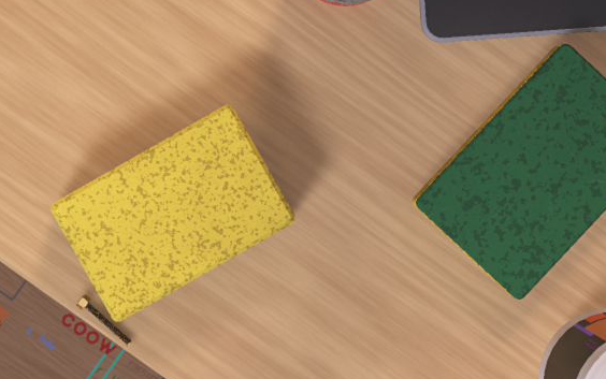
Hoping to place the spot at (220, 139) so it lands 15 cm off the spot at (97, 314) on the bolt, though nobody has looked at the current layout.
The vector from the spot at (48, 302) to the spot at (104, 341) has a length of 6 cm.
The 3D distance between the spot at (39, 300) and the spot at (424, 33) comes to 80 cm.
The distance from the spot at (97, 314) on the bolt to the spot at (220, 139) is 11 cm.
